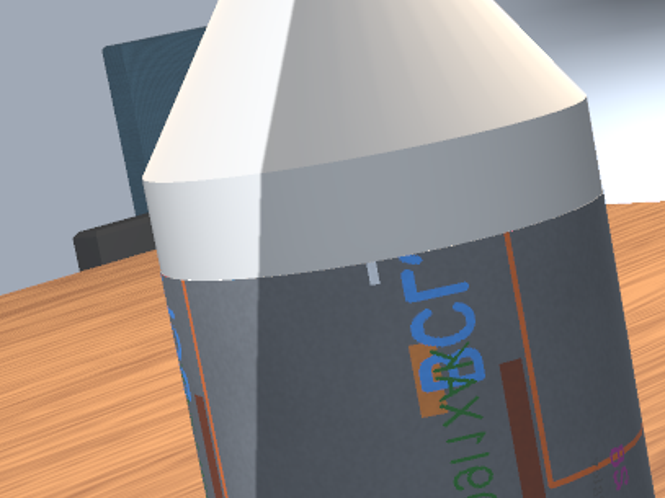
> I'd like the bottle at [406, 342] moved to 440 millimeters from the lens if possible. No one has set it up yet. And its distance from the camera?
251 millimeters
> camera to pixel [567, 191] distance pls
261 millimeters
